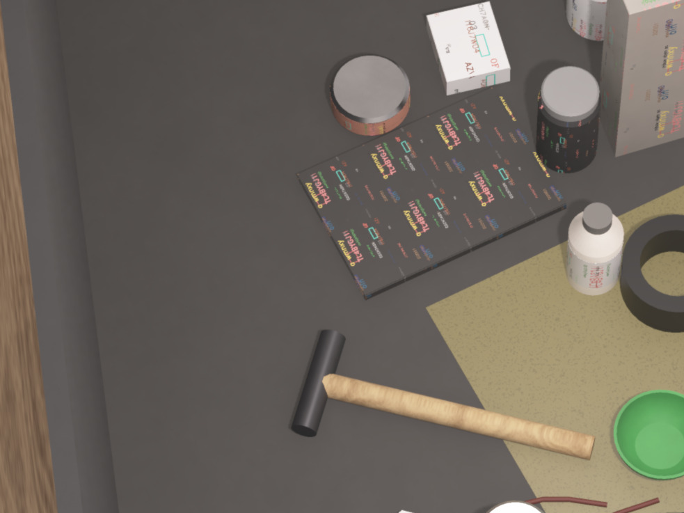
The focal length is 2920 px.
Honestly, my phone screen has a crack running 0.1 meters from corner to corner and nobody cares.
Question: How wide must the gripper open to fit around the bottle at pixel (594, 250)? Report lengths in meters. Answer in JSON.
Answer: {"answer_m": 0.05}

